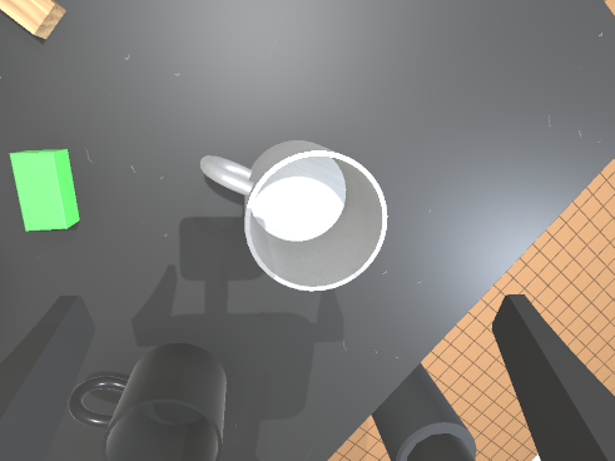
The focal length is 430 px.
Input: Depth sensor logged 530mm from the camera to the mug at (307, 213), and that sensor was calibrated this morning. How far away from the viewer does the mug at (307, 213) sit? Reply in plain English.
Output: The distance from the camera to the mug at (307, 213) is 530mm.
